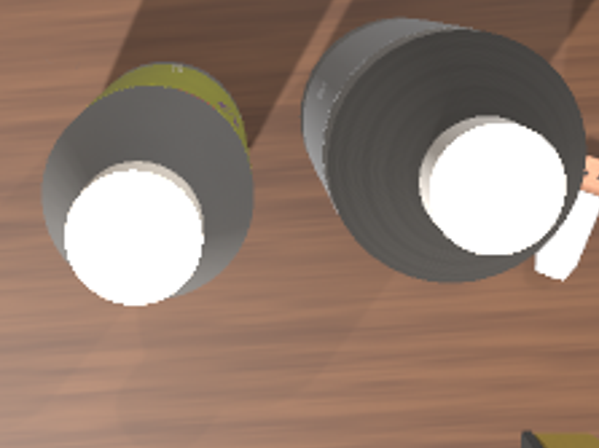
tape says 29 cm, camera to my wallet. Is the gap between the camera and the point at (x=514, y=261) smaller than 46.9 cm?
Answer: Yes
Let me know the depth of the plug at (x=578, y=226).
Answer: 39.9 cm
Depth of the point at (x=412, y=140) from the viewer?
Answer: 27.3 cm
